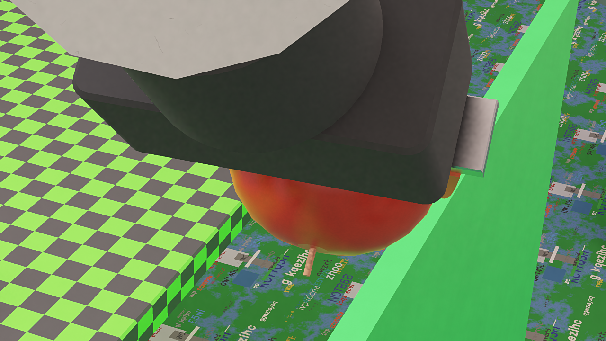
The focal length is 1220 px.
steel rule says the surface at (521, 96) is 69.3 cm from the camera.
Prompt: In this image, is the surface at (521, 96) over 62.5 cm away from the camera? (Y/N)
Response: Y

